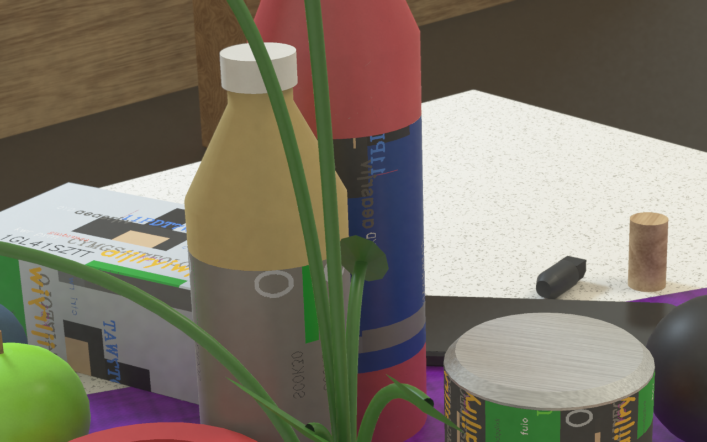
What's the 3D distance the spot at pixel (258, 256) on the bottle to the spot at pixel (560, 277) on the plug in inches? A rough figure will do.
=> 12
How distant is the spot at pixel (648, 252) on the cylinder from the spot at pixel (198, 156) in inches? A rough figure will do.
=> 106
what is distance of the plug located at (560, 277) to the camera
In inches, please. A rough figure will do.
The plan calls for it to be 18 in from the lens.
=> 34
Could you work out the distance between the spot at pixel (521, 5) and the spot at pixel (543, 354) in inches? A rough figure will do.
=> 173
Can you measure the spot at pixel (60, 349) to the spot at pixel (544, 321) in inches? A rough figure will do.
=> 13
